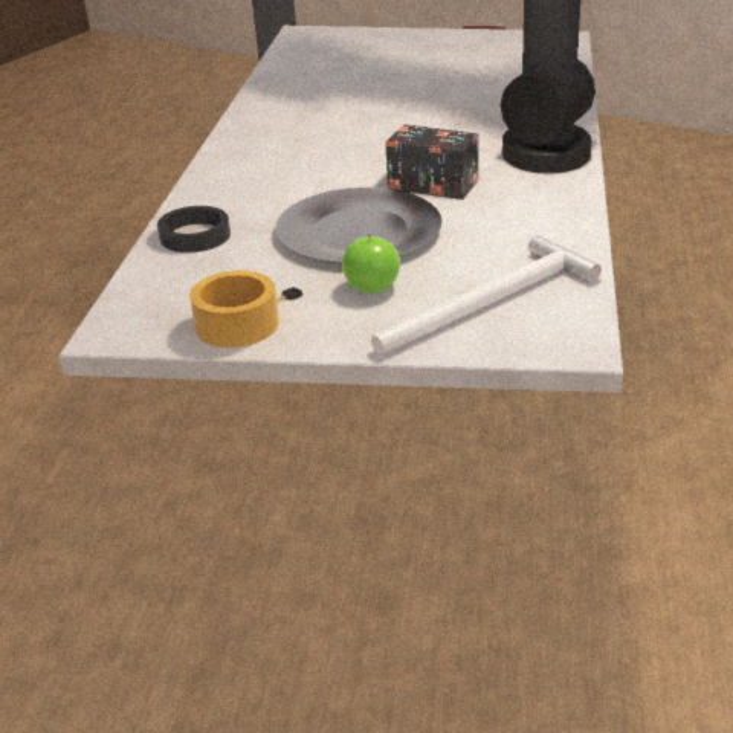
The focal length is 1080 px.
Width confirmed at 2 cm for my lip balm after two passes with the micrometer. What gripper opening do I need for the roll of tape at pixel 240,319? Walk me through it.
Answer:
Depth ≈ 126.4 cm
Endpoints: (192, 315), (275, 302)
Span in pixels = √((275 − 192)² + (315 − 302)²) = 84 px
True span = depth × span in pixels ÷ focal length = 126.4 × 84 ÷ 1080 = 9.8 cm
